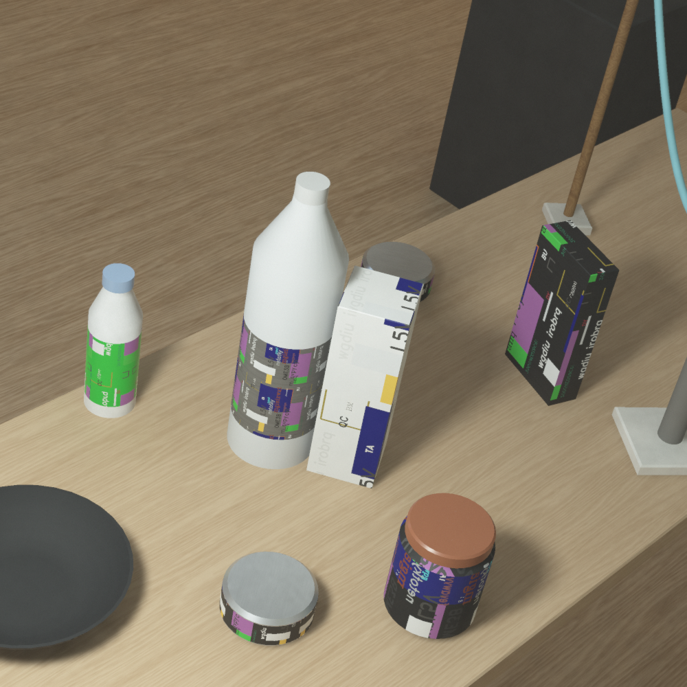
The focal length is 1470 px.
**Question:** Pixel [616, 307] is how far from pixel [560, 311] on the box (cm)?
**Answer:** 24 cm

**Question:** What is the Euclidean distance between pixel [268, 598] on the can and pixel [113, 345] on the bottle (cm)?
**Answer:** 30 cm

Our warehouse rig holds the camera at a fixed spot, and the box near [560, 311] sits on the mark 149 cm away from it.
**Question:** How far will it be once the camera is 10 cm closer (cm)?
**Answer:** 139 cm

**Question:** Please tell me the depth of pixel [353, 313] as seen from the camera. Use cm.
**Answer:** 129 cm

